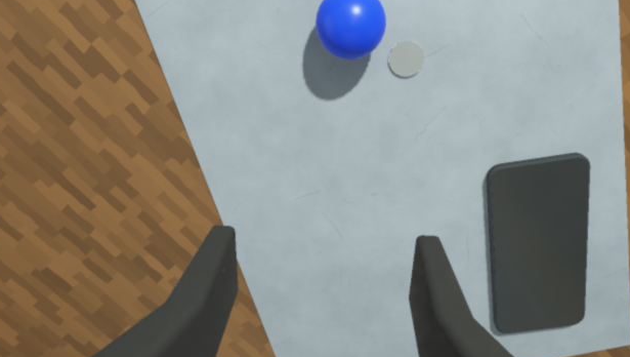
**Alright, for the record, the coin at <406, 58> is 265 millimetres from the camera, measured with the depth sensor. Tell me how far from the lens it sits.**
265 millimetres

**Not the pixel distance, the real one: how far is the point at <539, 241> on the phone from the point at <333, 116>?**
146 millimetres

